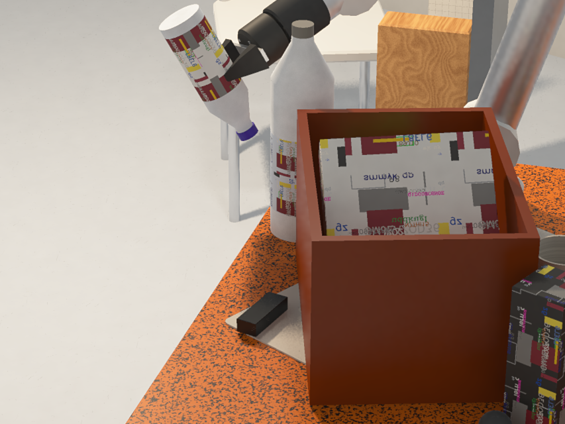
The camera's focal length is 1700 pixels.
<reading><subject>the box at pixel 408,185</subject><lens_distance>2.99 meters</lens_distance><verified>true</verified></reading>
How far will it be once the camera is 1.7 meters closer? 1.29 meters
